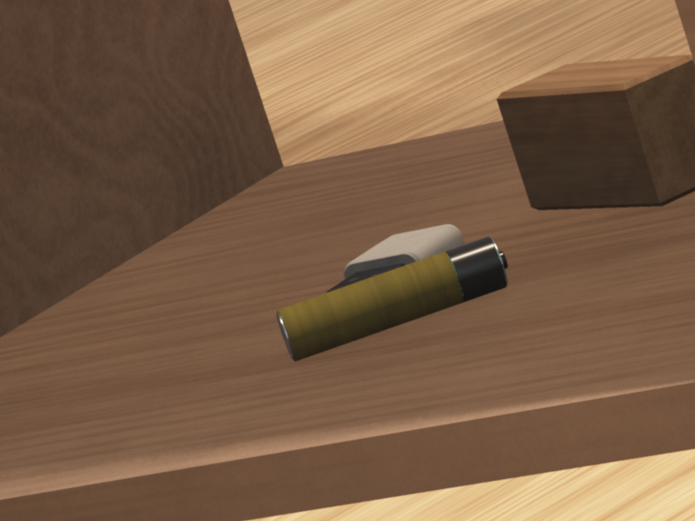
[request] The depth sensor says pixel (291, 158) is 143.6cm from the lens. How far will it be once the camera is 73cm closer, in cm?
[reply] That would be 70.6cm.
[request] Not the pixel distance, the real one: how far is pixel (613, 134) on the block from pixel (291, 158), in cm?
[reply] It comes to 33.9cm.
